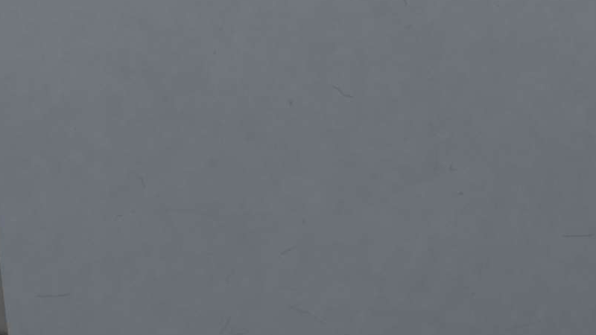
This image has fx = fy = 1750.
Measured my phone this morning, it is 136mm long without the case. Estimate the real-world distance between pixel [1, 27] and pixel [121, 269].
54mm
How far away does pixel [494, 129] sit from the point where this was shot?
347mm
